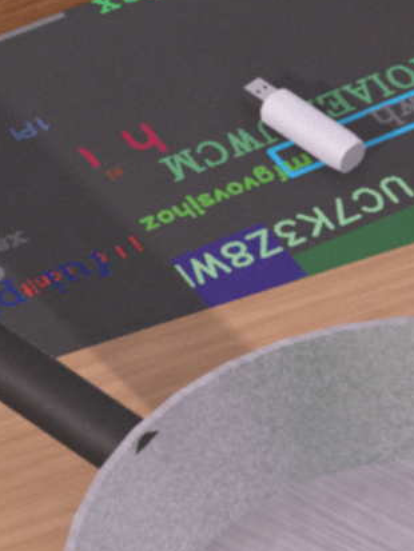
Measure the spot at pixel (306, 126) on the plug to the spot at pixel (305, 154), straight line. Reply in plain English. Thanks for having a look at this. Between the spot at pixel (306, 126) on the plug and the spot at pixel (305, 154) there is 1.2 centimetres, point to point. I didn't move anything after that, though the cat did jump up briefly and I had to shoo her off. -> You said it's 1.2 centimetres.
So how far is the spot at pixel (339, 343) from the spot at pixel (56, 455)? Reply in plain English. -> It comes to 10.3 centimetres.
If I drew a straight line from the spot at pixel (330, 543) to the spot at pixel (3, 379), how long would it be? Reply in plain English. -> I get 11.8 centimetres.
